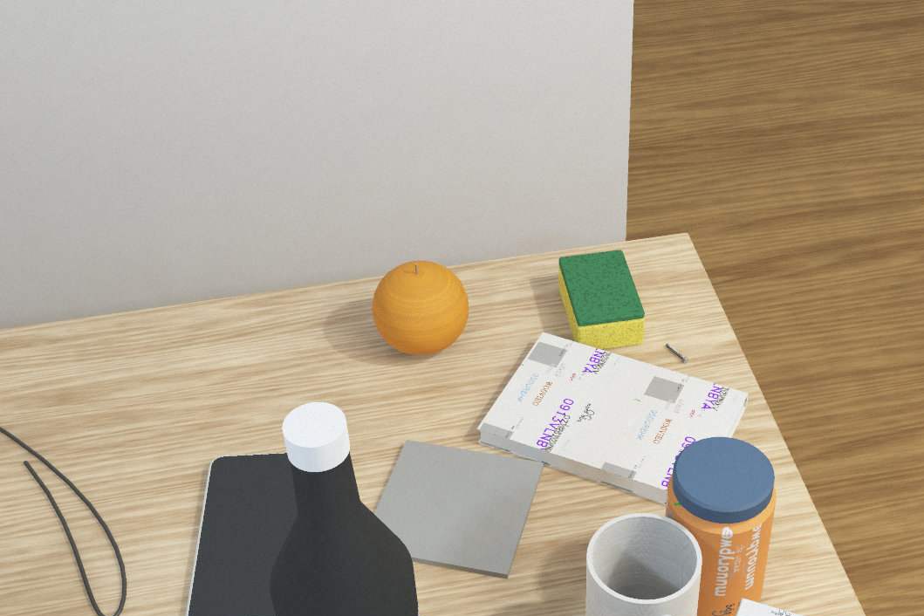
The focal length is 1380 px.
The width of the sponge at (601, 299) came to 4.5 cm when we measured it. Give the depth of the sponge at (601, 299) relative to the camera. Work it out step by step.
True size ≈ 4.5 cm, as given
Edges: (564, 305), (637, 295)
Size in the image = √((637 - 564)² + (305 - 295)²) = 74 px
Depth = focal length × true size / size in the image = 1380 × 4.5 / 74 = 83.9 cm
